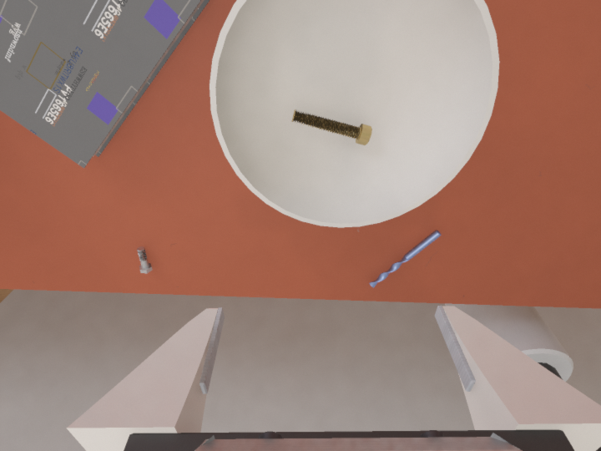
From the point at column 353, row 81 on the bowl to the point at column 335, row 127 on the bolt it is 2.8 cm.
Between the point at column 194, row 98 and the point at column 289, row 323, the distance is 55.8 cm.
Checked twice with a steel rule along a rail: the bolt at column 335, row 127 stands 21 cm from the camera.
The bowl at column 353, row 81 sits 20.4 cm from the camera.
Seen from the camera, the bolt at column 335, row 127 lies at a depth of 21 cm.
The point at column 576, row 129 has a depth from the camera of 22.1 cm.
